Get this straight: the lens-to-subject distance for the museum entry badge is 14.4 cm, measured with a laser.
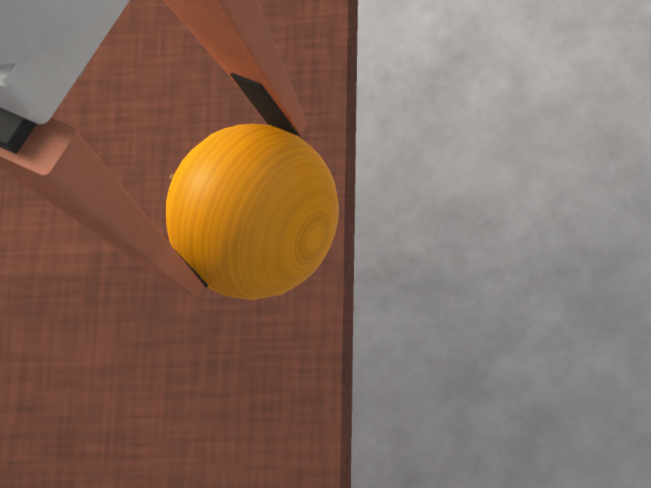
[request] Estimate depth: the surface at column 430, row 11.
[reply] Maybe 194.4 cm.
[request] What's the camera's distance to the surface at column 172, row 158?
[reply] About 100.9 cm.
